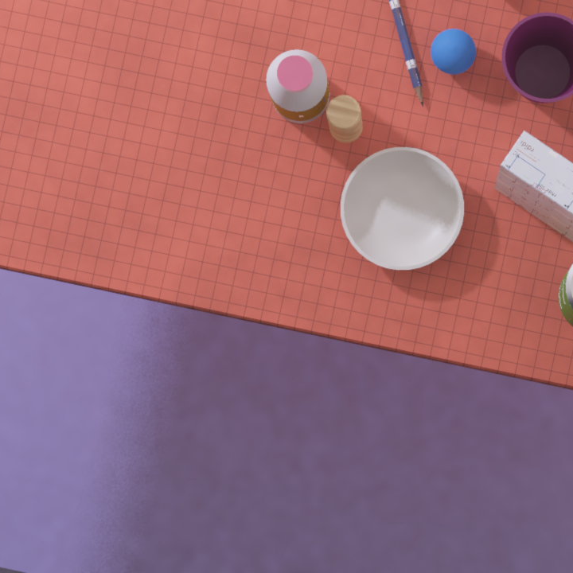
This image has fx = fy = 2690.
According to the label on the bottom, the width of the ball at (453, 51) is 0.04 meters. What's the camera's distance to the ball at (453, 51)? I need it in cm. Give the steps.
Physical size: about 4.0 cm (from the question)
Edges: (430, 51), (475, 51)
Size in pixels = 475 - 430 = 45 px
Depth = focal length * physical size / size in pixels = 2690 * 4.0 / 45 = 239.1 cm
